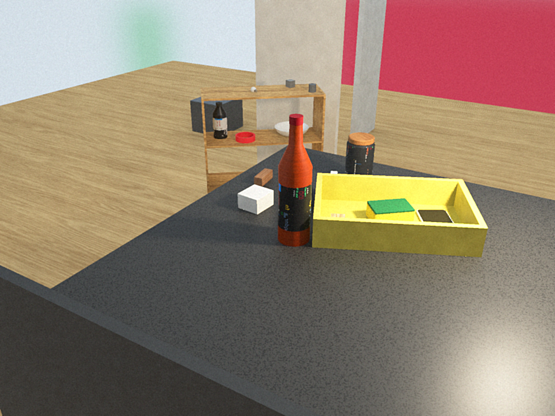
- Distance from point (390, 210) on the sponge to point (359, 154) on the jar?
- It comes to 24 cm.
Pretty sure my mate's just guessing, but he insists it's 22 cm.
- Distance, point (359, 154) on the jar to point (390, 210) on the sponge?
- It's about 24 cm.
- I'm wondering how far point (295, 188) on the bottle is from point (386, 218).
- 28 cm or so.
